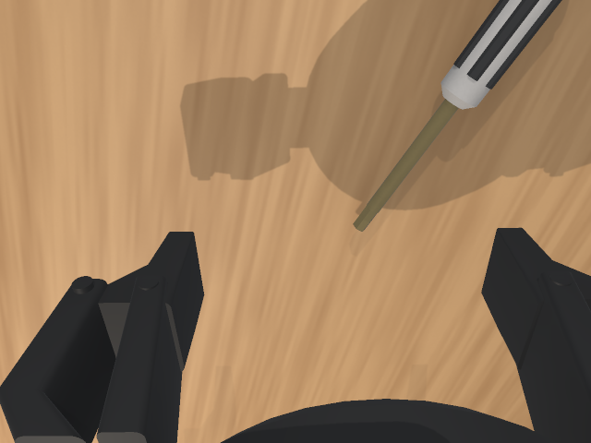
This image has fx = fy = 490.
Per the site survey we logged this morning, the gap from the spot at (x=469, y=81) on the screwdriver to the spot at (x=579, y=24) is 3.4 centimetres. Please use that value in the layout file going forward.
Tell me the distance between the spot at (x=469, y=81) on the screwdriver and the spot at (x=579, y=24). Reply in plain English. Going straight from the spot at (x=469, y=81) on the screwdriver to the spot at (x=579, y=24) covers 3.4 centimetres.
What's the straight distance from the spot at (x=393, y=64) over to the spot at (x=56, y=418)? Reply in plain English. The direct distance between the spot at (x=393, y=64) and the spot at (x=56, y=418) works out to 11.4 centimetres.
